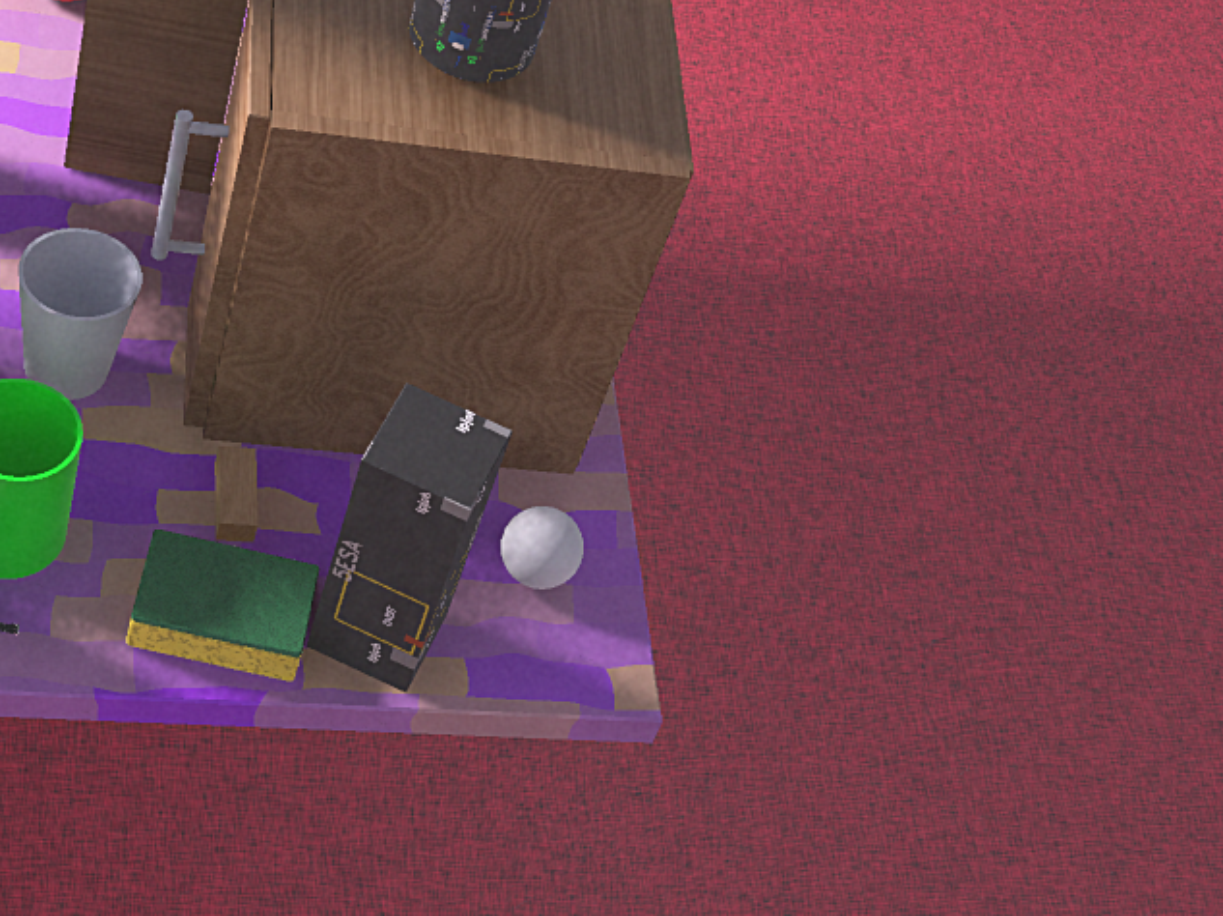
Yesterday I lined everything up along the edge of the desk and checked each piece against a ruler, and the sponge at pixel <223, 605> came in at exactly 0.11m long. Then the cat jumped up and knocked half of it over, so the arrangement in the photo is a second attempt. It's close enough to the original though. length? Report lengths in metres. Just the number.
0.11
